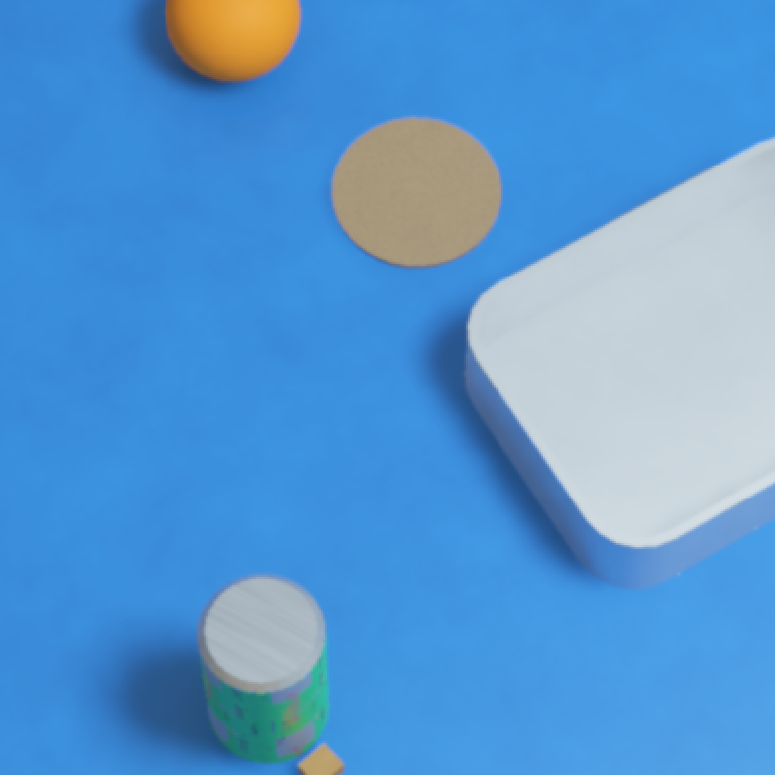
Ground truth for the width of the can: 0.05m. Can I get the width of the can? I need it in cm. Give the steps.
Real span ≈ 5.0 cm, as given
Answer: 5.0 cm
